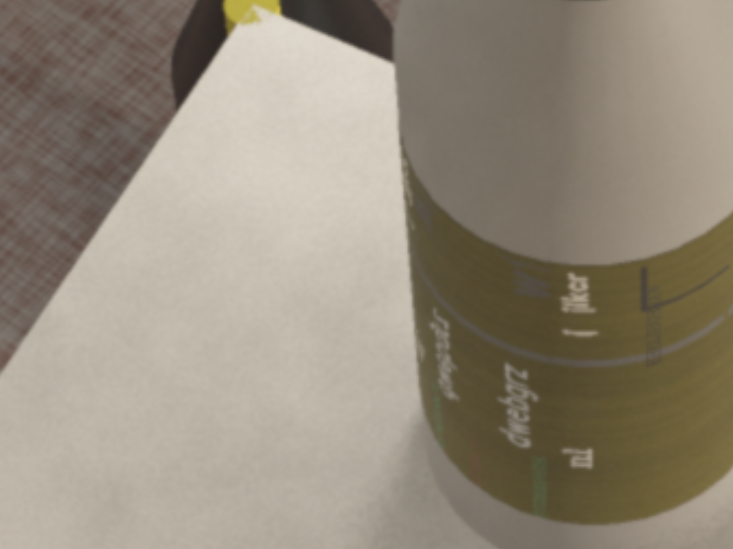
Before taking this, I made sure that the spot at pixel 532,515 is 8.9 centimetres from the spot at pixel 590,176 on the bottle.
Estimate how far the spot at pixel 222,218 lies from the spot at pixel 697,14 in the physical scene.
14.6 centimetres

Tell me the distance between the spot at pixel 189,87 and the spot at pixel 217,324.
49.5 centimetres

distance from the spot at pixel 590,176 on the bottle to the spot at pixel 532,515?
8.9 centimetres

